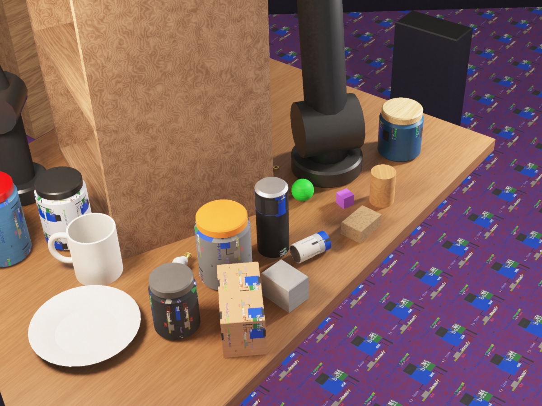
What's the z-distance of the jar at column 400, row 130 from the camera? ~1.55 m
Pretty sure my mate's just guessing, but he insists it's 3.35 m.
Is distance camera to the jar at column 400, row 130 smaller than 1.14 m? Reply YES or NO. NO
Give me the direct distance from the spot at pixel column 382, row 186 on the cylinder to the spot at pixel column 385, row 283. ~1.19 m
